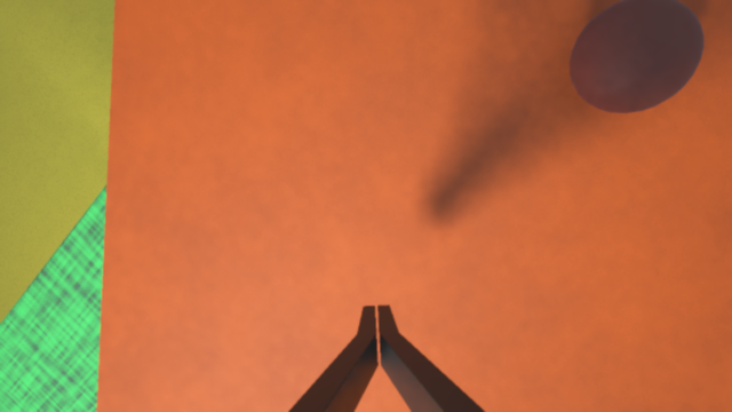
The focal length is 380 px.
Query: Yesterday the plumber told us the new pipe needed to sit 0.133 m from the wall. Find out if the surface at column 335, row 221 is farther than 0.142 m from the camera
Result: yes
